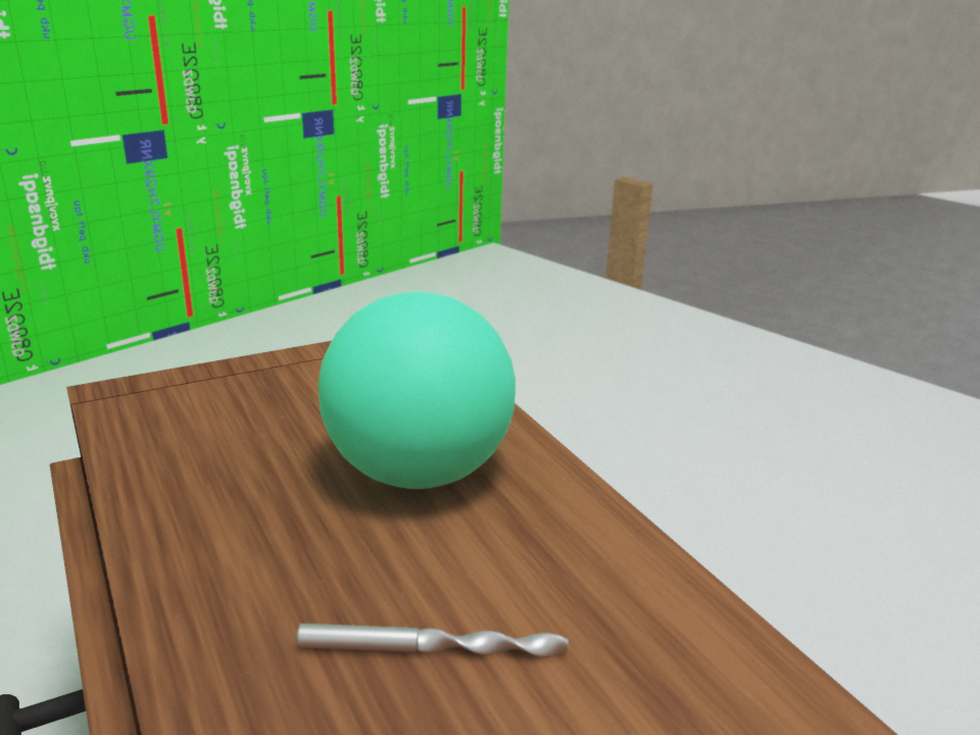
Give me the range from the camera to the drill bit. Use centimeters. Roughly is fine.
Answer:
23 cm
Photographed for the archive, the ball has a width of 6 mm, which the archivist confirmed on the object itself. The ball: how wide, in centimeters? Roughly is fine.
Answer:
About 6 cm, going by the photo. Is 6 mm a typo?
